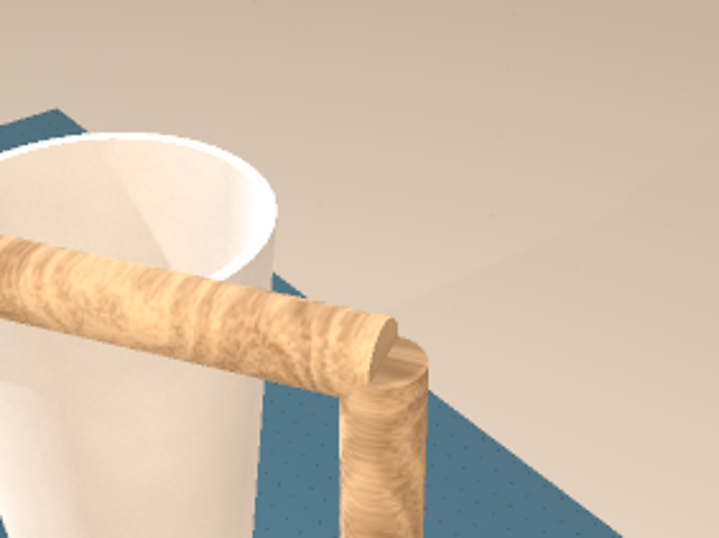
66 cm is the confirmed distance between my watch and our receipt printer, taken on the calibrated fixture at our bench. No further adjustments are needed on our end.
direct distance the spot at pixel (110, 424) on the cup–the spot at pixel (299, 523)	59 cm
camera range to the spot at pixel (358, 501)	25 cm
